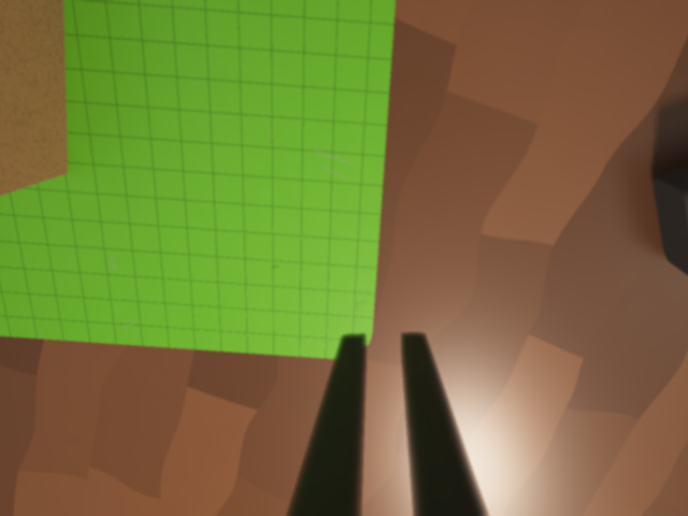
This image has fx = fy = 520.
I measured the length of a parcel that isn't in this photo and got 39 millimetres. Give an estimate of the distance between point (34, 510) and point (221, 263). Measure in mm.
Approx. 148 millimetres.
